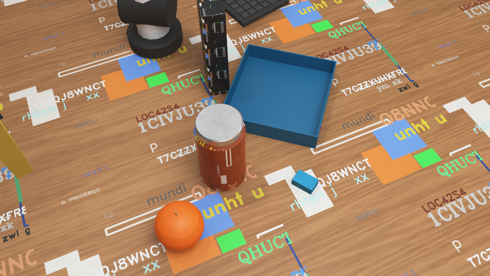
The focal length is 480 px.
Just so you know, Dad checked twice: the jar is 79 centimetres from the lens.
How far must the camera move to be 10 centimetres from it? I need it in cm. 69 centimetres
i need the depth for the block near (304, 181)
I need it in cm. 89.9 centimetres
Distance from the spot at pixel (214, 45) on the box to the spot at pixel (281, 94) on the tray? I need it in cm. 20 centimetres
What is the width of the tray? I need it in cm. 20.8 centimetres
